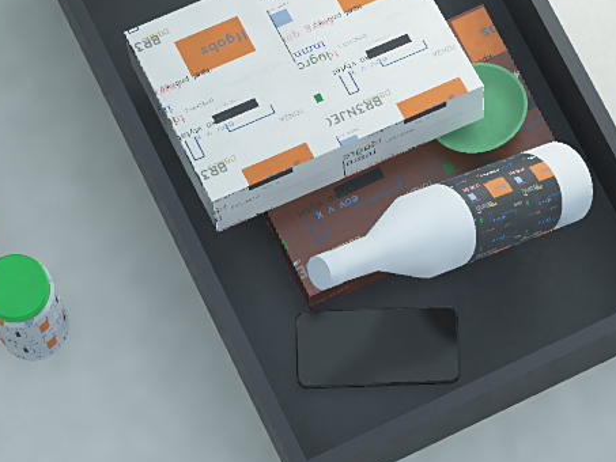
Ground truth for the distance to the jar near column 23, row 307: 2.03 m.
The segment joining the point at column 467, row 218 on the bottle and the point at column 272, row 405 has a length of 0.19 m.
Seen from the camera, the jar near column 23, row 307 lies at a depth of 2.03 m.
